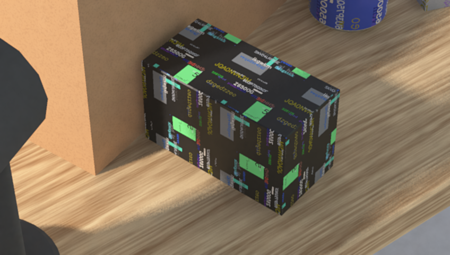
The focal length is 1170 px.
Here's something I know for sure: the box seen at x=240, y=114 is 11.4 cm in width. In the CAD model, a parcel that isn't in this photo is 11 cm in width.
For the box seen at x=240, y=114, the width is 11.4 cm.
